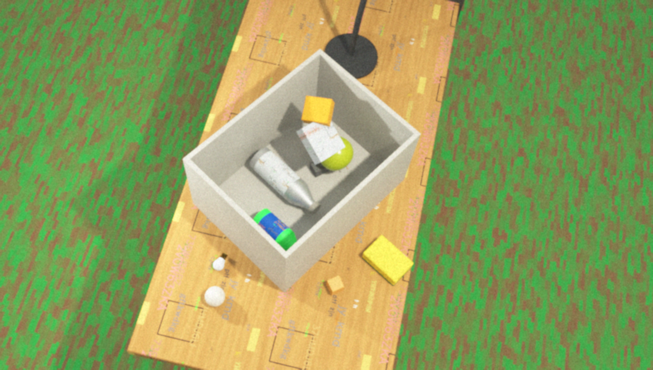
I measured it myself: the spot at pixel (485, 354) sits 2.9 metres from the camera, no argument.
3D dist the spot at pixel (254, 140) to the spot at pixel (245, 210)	0.22 metres
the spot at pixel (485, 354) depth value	2.9 metres
